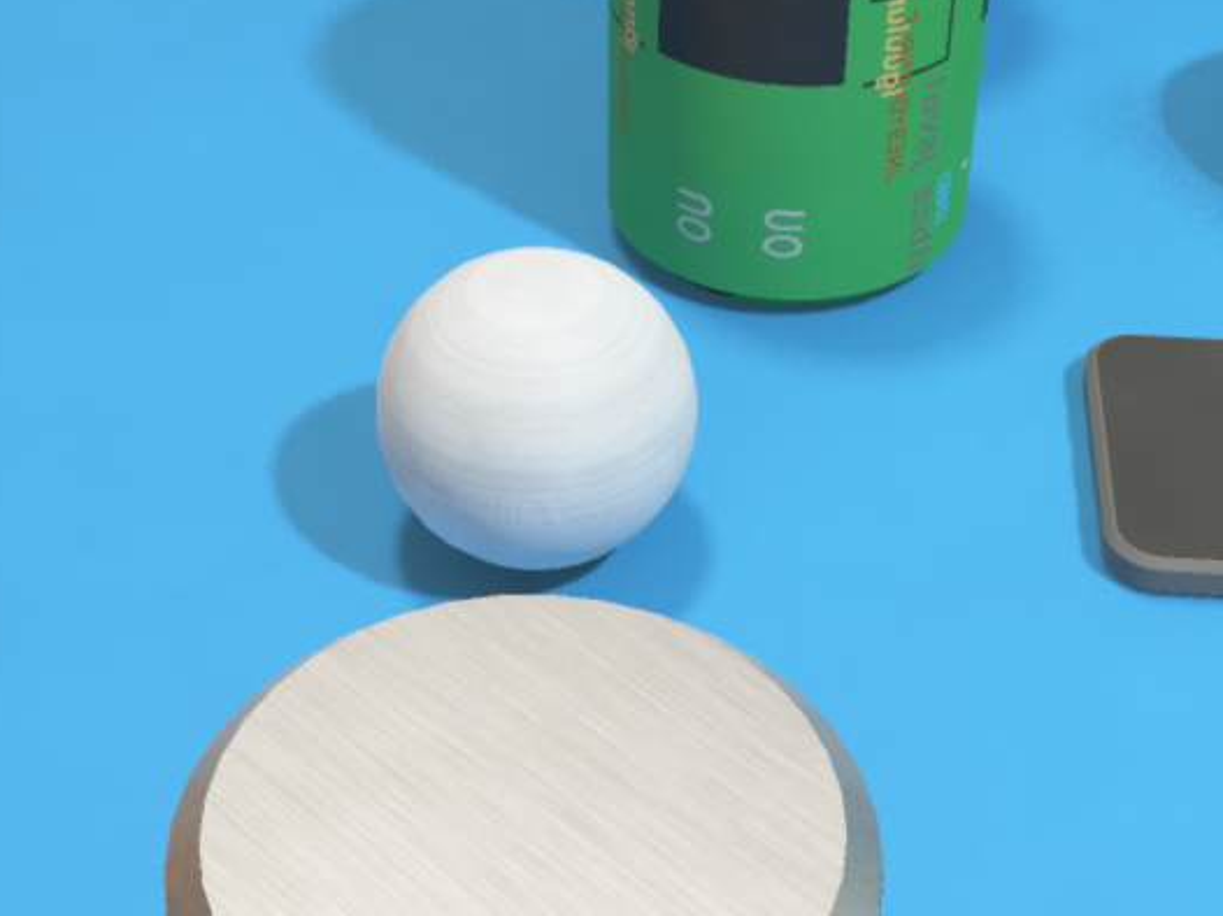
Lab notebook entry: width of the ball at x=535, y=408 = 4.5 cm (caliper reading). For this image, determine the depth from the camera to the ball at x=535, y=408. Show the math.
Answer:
Physical size ≈ 4.5 cm, as given
Opposite edges: (377, 408), (696, 408)
Apparent size = 696 − 377 = 319 px
Focal length ≈ 2460 px
Depth = focal length × physical size ÷ apparent size = 2460 × 4.5 ÷ 319 = 34.7 cm
